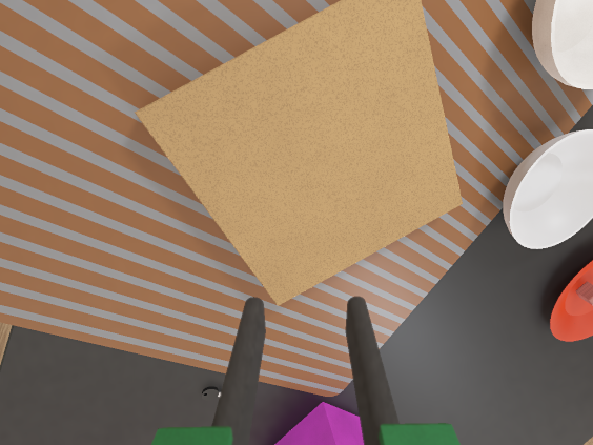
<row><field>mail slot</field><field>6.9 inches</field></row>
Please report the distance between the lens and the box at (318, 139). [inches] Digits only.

9.1

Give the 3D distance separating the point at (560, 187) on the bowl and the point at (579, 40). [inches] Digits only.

5.7

